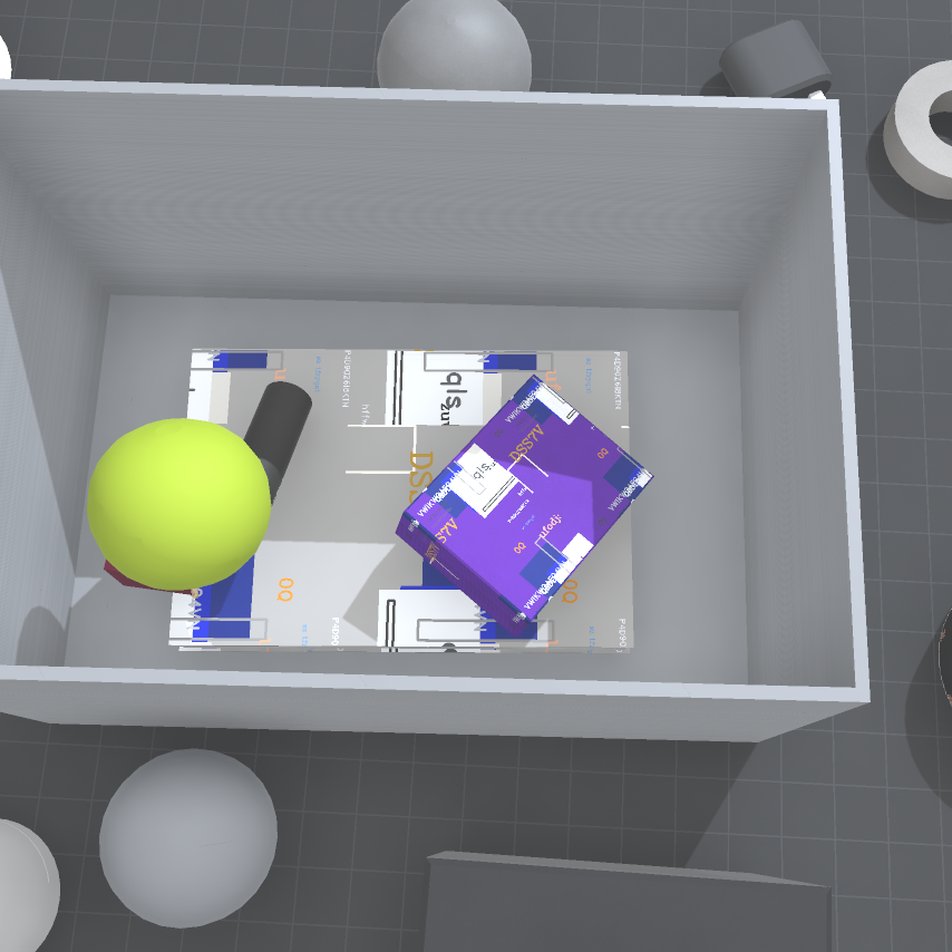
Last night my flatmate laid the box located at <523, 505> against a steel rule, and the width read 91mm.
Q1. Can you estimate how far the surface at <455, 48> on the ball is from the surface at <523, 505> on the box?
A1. 212mm

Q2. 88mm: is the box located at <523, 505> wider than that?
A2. Yes

